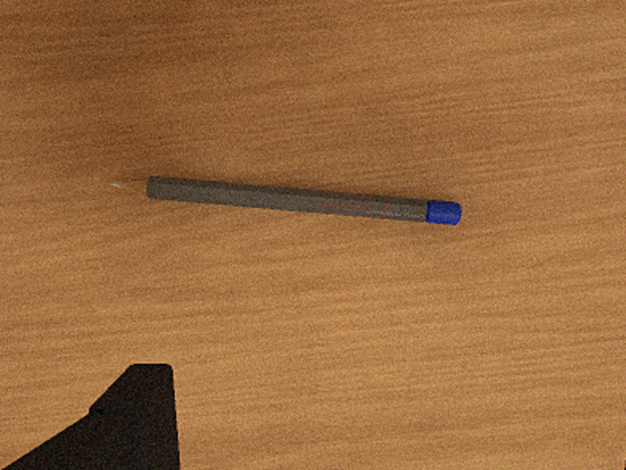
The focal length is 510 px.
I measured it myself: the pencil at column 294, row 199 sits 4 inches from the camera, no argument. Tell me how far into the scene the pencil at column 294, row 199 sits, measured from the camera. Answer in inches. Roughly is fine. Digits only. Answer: 4
